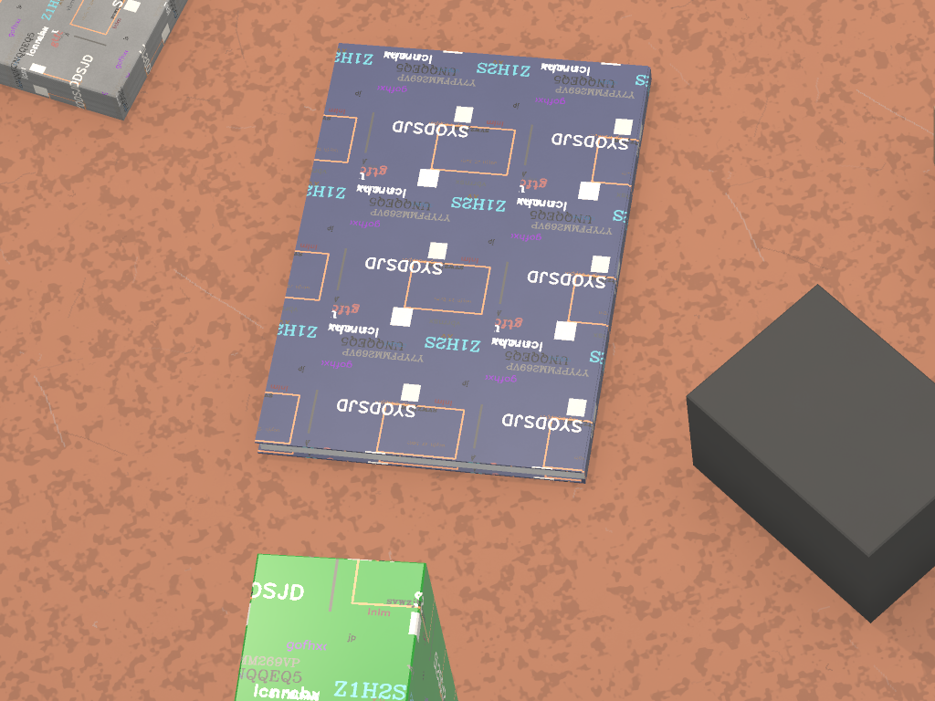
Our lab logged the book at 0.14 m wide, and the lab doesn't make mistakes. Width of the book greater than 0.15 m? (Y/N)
N

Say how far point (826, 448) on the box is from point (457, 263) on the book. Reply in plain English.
I get 0.2 m.

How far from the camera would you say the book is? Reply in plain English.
1.7 m from the camera.

